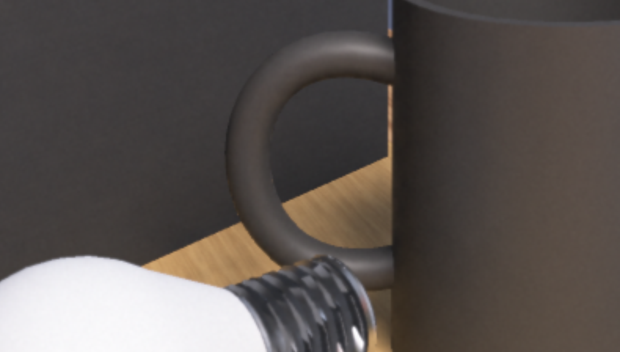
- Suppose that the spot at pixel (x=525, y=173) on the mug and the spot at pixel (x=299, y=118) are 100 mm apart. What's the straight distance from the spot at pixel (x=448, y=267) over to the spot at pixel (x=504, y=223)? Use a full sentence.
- A straight line from the spot at pixel (x=448, y=267) to the spot at pixel (x=504, y=223) would be 13 mm long.
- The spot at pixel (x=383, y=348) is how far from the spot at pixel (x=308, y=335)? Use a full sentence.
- Taking depth into account, the spot at pixel (x=308, y=335) and the spot at pixel (x=383, y=348) are 44 mm apart.
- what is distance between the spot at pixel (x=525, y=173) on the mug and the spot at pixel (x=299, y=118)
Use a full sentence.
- Measured point to point, the spot at pixel (x=525, y=173) on the mug and the spot at pixel (x=299, y=118) are 100 mm apart.
